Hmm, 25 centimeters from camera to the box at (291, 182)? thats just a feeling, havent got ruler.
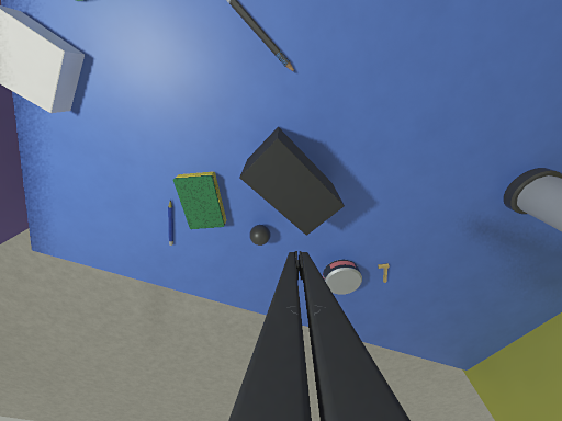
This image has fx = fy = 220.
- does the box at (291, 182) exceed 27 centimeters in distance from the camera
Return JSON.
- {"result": true}
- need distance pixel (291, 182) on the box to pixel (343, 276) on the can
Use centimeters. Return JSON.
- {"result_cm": 28}
